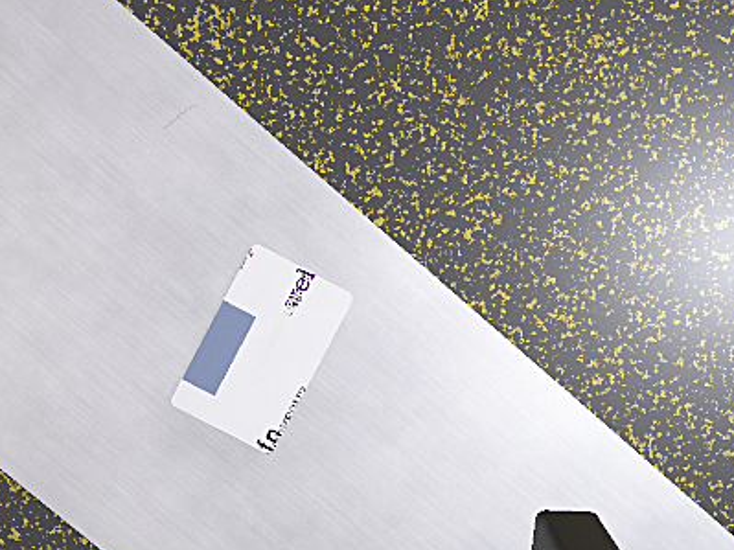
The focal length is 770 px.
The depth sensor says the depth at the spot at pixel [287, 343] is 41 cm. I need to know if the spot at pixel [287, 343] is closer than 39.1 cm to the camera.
no
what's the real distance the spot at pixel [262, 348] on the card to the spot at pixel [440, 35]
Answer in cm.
19.4
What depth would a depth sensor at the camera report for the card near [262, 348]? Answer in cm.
40.9
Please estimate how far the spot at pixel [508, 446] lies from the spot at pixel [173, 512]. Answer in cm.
18.5
